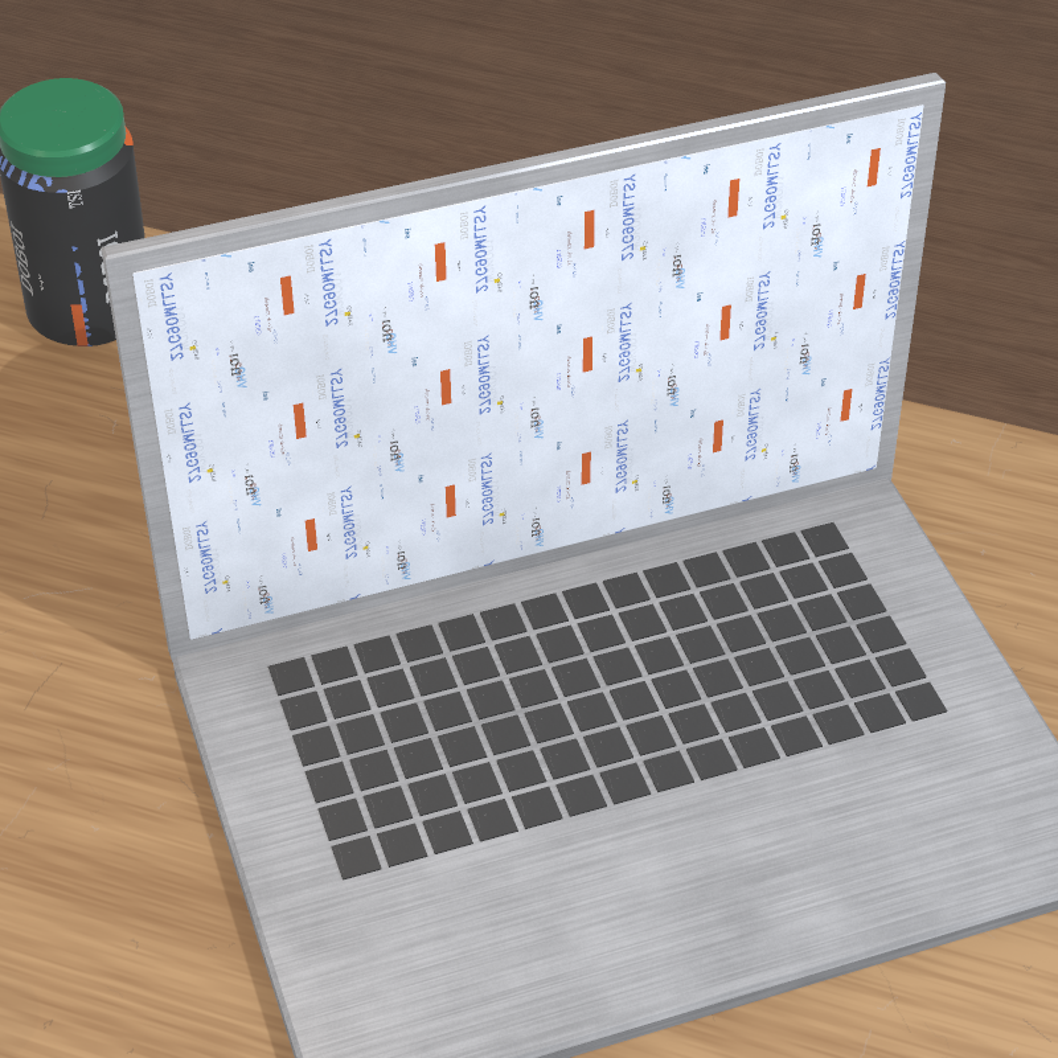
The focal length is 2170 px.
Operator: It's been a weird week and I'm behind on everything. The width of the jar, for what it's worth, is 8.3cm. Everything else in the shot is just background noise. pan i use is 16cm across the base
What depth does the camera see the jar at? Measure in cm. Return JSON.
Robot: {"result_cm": 136}
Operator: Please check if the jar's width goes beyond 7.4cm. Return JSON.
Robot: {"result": true}
